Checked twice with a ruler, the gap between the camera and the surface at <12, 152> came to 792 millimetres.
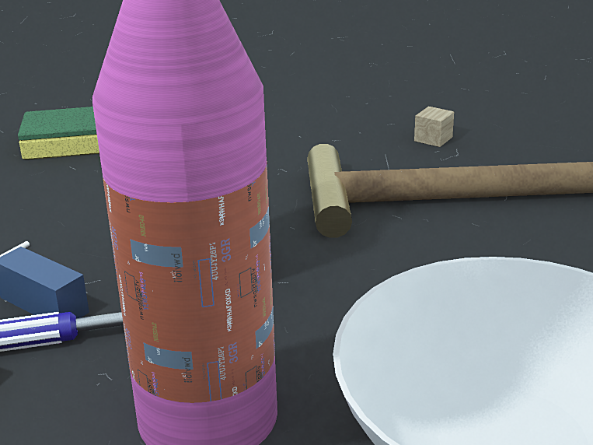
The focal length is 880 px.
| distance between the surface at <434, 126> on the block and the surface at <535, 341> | 314 millimetres |
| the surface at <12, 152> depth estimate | 792 millimetres |
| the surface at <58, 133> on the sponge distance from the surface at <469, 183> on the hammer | 356 millimetres |
